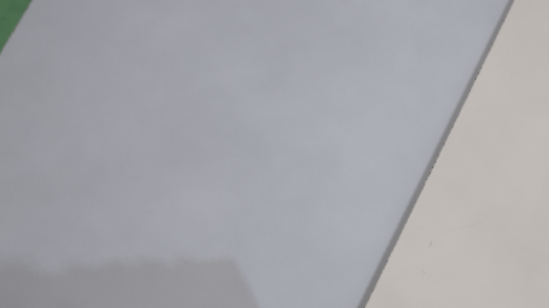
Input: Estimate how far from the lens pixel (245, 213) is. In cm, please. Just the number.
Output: 21.3
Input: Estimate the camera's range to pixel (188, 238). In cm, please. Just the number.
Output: 20.8
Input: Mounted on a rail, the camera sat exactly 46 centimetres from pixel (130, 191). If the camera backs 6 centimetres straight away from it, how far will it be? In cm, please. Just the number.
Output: 52
